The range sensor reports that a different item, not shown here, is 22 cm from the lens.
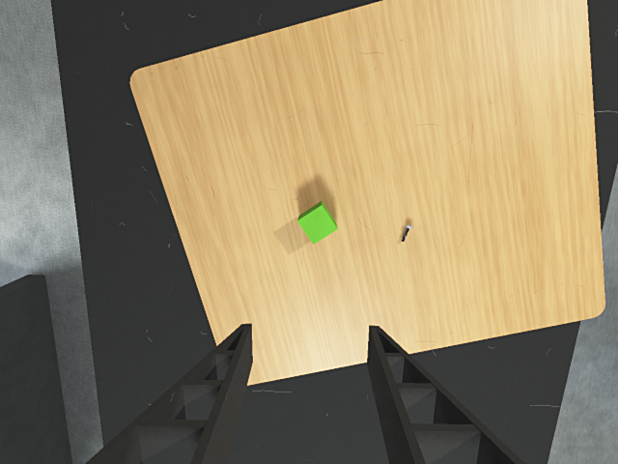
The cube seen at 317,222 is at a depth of 33.4 cm.
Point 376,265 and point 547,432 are 28.2 cm apart.
